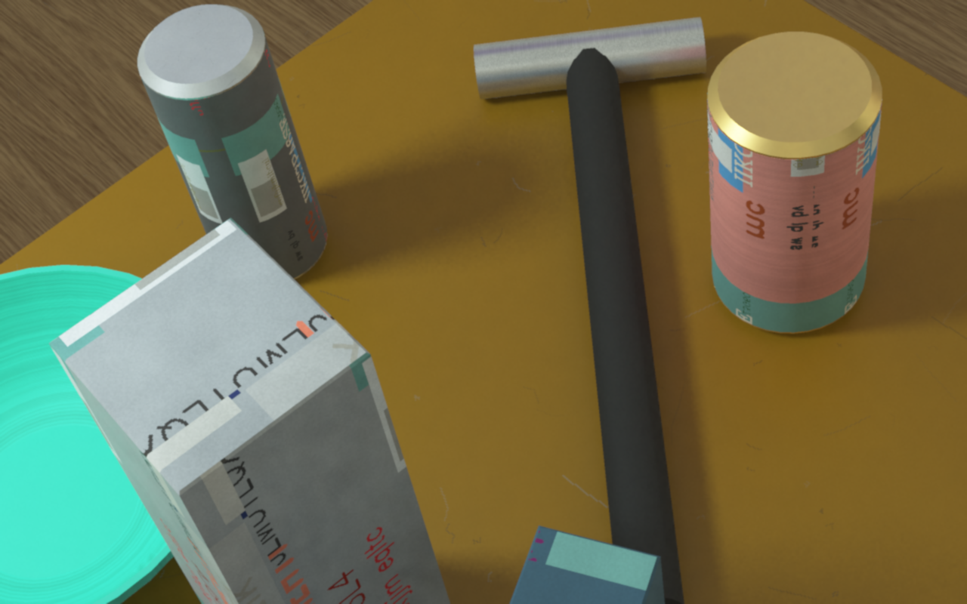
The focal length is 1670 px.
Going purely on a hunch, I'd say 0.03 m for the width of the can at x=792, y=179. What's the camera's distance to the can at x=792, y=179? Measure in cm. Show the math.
Physical size ≈ 6.4 cm
Endpoints: (709, 182), (874, 182)
Size in pixels = 874 − 709 = 165 px
Distance = focal length × physical size / size in pixels = 1670 × 6.4 / 165 = 64.8 cm
